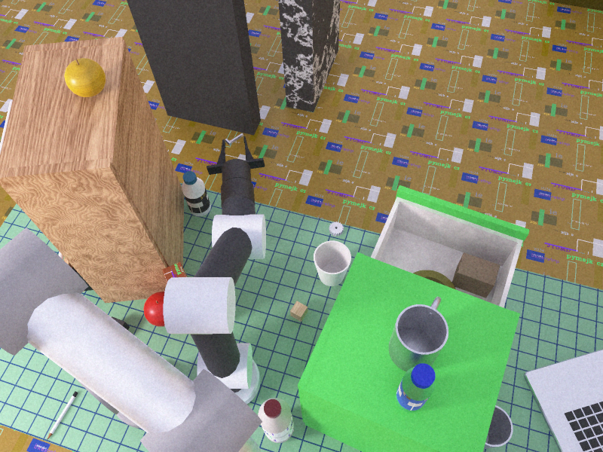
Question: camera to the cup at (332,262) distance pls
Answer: 126 cm from the camera.

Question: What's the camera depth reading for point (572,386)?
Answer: Its depth is about 110 cm.

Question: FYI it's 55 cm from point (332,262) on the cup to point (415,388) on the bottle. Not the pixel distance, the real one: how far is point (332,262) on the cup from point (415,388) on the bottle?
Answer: I'll go with the given 55 cm.

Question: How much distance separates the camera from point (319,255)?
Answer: It's 120 cm away.

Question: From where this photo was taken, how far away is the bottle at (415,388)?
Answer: The camera is 72 cm from the bottle at (415,388).

